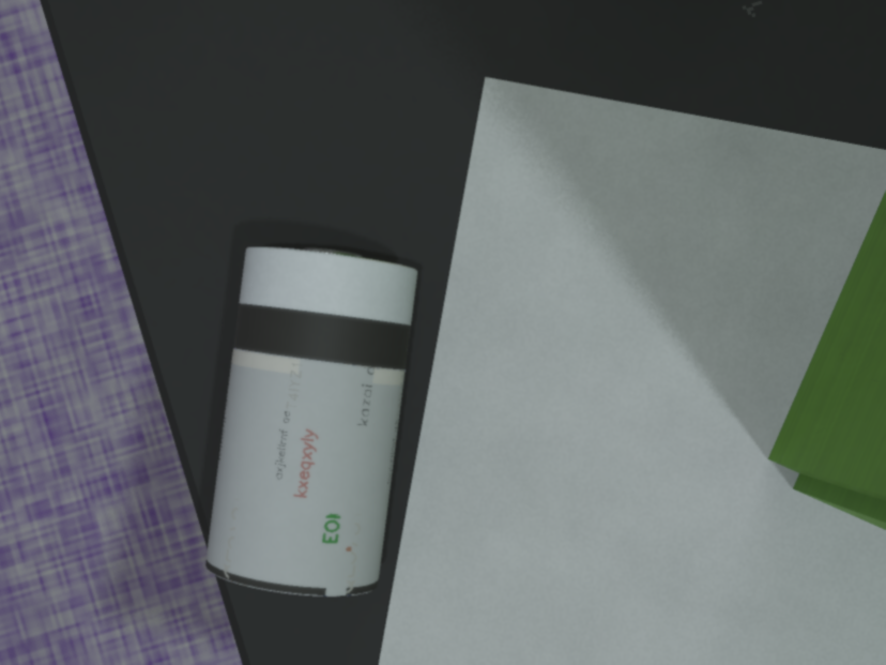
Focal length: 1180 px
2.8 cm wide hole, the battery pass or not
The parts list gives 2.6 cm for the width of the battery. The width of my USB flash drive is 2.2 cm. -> yes
